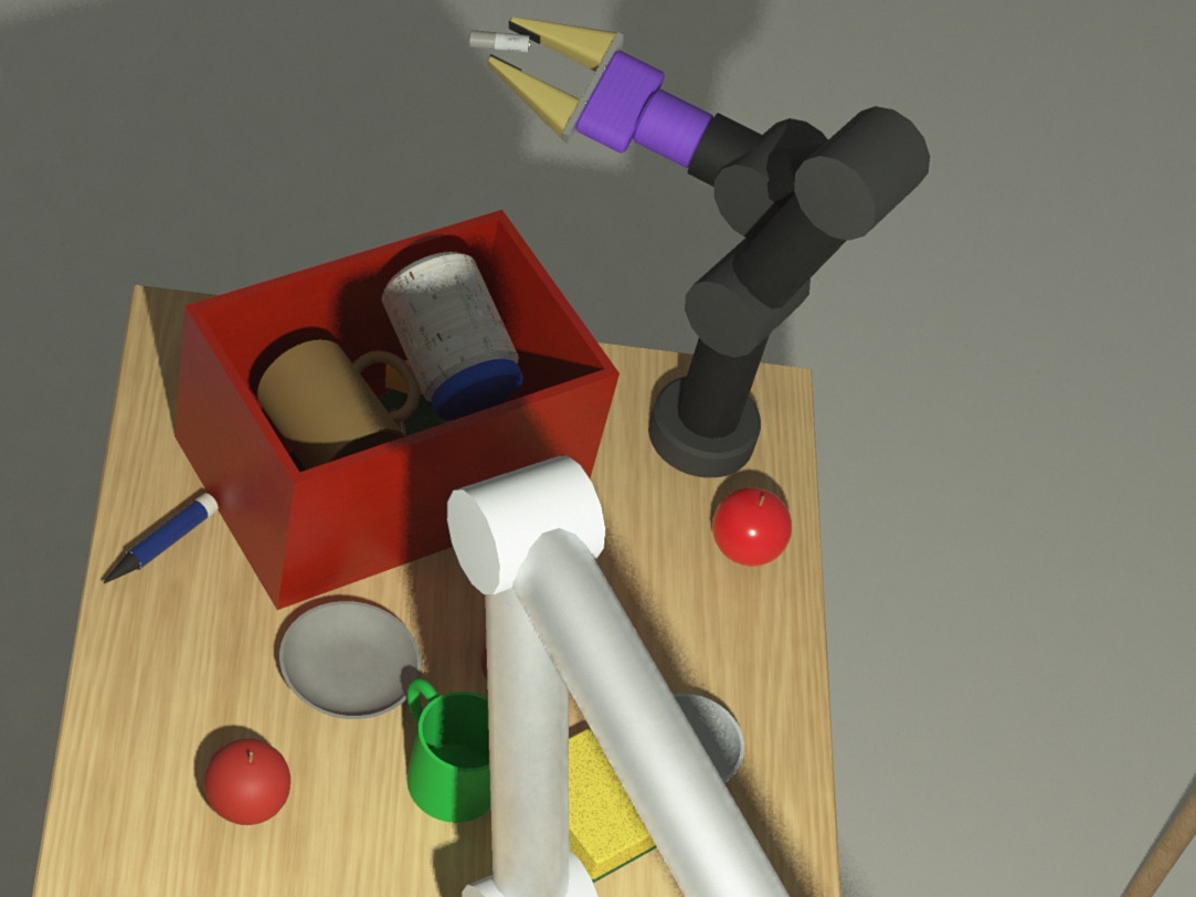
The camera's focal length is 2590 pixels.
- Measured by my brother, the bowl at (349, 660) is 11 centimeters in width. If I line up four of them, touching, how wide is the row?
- 44 centimeters
